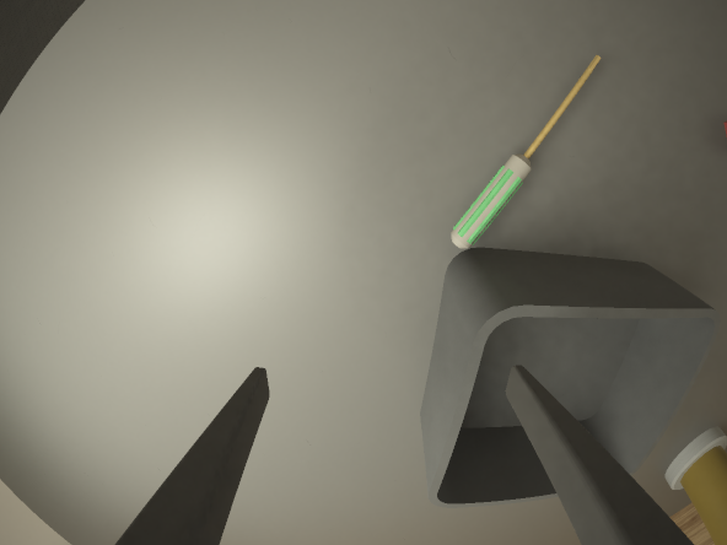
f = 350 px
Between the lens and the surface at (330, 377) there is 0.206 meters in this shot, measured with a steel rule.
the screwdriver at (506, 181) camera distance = 0.147 meters.
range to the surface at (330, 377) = 0.206 meters.
